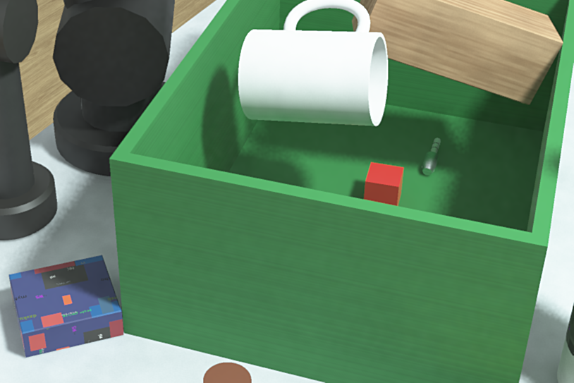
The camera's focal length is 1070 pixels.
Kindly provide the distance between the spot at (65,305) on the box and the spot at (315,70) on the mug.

About 267 millimetres.

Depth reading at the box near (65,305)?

About 831 millimetres.

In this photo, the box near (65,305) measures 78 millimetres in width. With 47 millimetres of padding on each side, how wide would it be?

172 millimetres.

